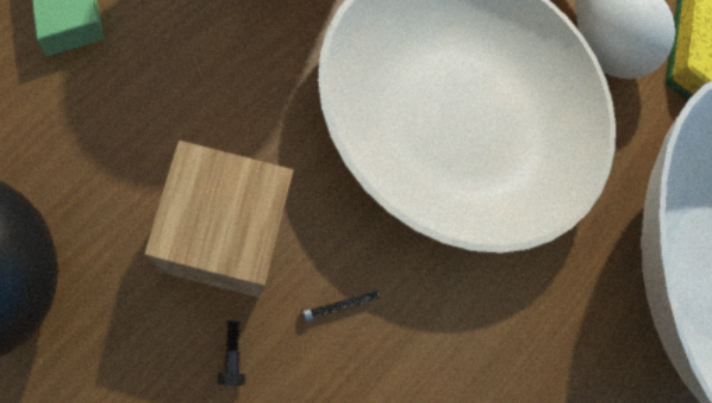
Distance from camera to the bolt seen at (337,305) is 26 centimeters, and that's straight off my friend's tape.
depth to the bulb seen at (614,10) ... 29 centimeters
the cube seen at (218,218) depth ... 22 centimeters
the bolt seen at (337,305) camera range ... 26 centimeters
